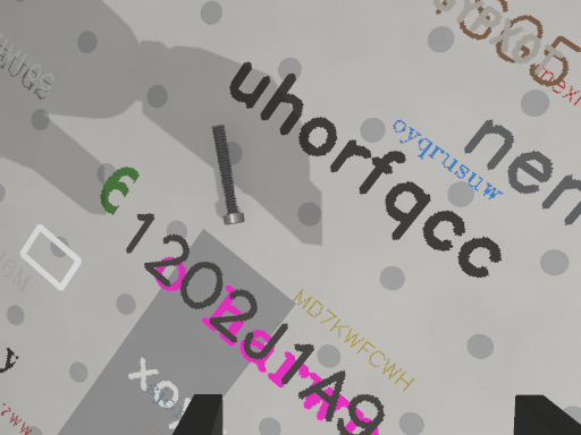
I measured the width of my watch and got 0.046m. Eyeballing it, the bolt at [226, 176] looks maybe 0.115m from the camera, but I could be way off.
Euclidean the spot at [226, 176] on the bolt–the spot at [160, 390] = 0.11m
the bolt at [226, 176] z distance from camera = 0.212m
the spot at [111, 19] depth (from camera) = 0.227m
